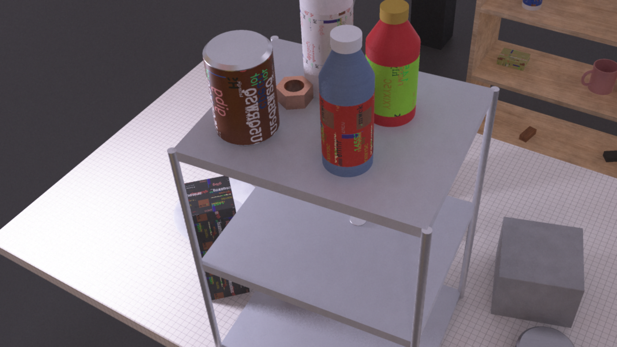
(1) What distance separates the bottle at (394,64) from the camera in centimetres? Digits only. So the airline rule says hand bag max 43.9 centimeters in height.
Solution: 75.1
